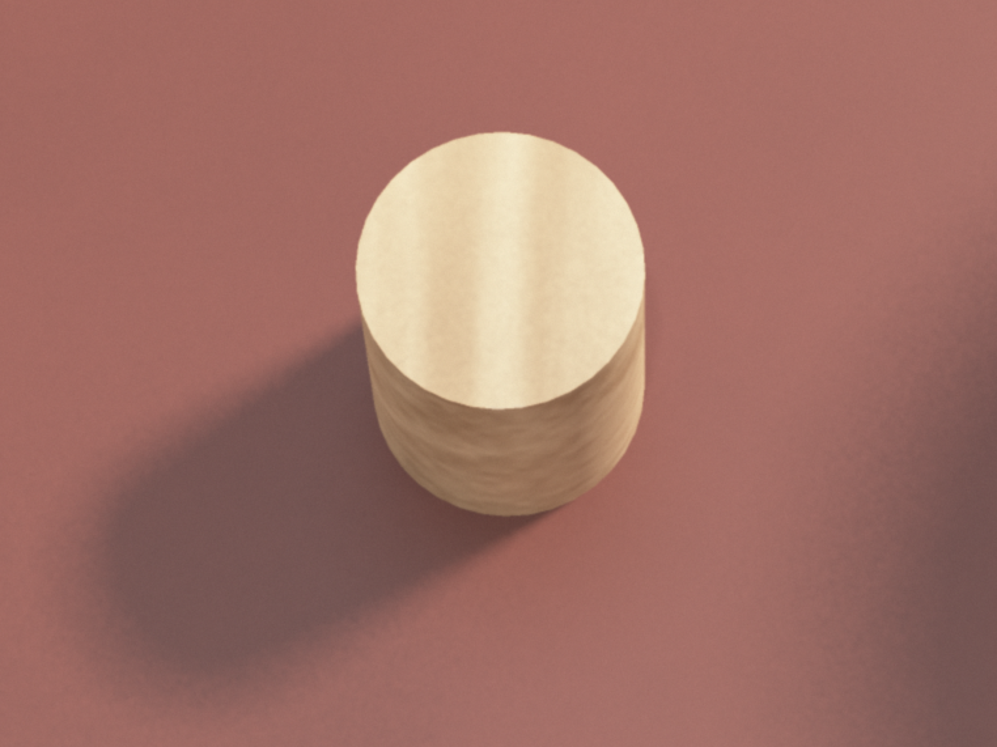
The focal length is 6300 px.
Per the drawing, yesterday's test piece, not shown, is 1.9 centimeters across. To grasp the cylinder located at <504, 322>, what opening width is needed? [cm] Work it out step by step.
Distance: about 58.2 cm
Opposite edges: (363, 323), (644, 323)
Size in pixels = 644 - 363 = 281 px
True size = distance * size in pixels / focal length = 58.2 * 281 / 6300 = 2.6 cm
